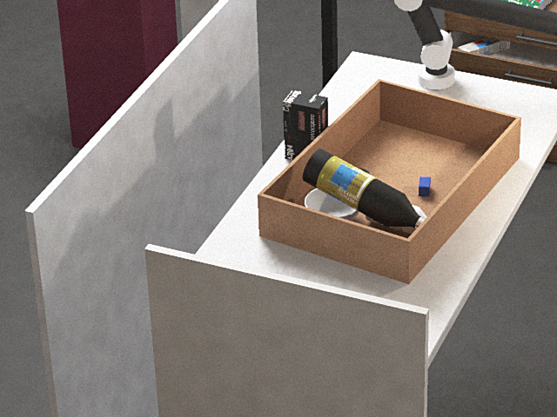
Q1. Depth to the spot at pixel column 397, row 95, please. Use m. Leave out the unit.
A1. 4.9

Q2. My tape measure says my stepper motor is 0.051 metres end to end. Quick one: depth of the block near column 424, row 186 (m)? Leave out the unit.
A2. 4.6

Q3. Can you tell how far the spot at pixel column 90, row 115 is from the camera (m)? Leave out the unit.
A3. 6.3

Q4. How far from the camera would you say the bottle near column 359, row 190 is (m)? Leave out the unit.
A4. 4.4

